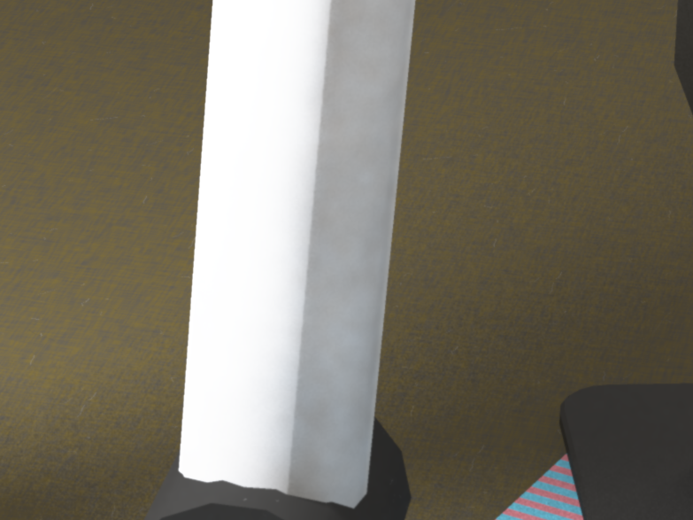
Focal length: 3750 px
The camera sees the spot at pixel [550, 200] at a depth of 2 m.
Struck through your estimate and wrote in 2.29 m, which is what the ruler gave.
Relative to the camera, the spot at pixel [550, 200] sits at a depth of 2.29 m.
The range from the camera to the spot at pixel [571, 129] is 2.39 m.
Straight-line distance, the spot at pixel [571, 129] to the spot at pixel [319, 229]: 0.9 m.
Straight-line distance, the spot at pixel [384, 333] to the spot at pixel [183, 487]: 0.56 m.
